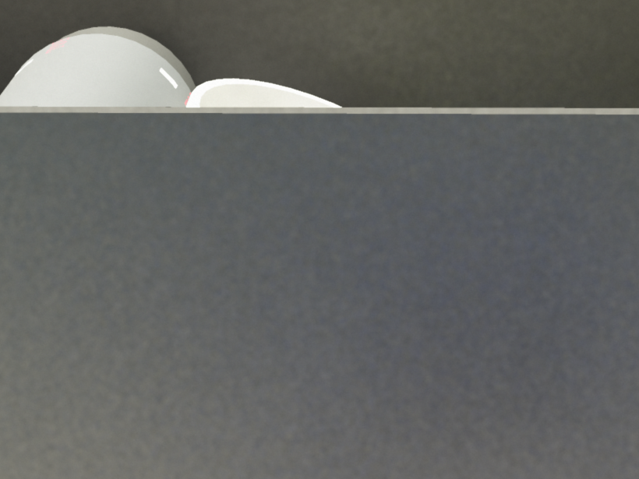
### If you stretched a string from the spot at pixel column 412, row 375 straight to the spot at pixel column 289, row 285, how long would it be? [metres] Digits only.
0.04

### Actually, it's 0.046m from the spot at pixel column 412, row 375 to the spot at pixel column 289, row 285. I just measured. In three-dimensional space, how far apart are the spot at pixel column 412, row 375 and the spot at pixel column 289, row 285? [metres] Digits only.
0.046

